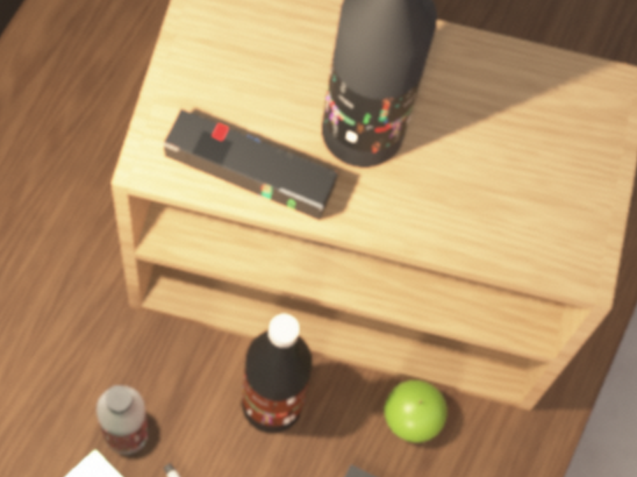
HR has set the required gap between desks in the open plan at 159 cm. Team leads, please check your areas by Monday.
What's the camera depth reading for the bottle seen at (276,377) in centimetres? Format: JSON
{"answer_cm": 160}
